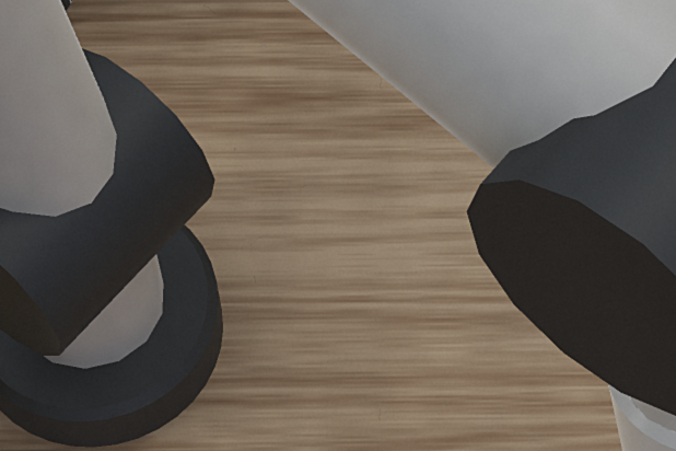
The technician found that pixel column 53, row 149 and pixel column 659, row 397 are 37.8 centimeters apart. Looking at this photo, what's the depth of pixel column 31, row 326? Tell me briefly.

Relative to the camera, pixel column 31, row 326 sits at a depth of 102.6 centimeters.

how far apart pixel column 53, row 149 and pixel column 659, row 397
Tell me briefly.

The 3D distance between pixel column 53, row 149 and pixel column 659, row 397 comes to 37.8 centimeters.

